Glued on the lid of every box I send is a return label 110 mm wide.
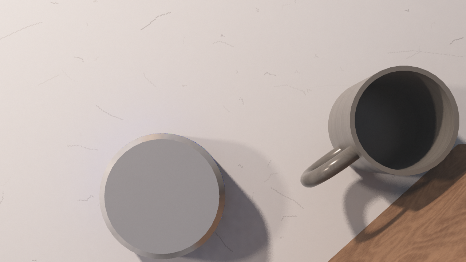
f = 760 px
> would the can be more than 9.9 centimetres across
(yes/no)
no
